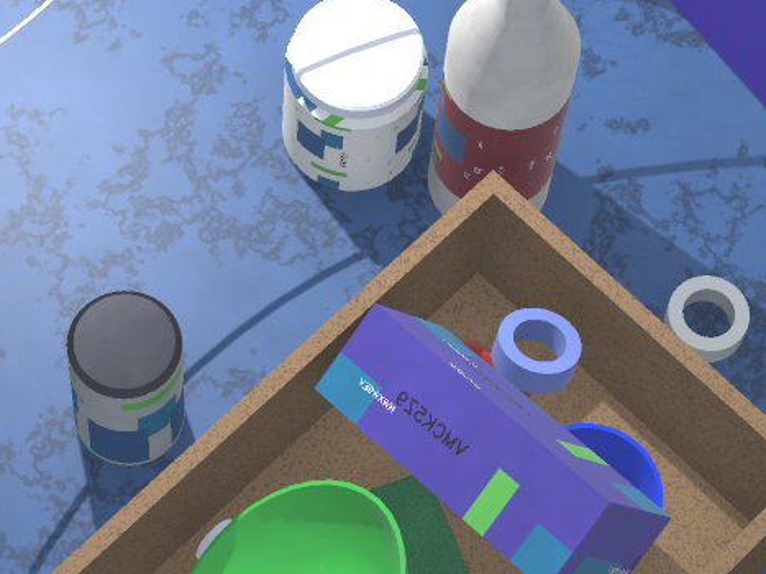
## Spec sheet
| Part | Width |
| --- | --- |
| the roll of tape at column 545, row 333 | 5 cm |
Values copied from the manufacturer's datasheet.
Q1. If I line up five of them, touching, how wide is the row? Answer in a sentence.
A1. That would be 25 cm.

